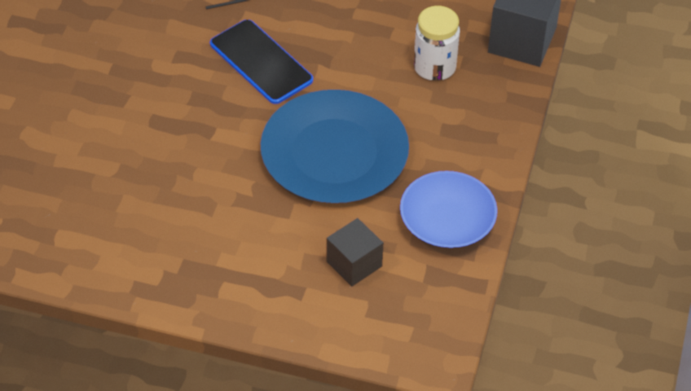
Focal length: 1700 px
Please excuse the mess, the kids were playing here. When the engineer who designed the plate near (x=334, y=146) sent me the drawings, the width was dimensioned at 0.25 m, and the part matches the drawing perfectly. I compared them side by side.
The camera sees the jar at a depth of 2.92 m.
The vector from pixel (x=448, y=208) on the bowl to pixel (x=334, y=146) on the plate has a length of 0.23 m.
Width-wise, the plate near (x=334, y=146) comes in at 0.25 m.
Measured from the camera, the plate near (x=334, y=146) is 2.9 m away.
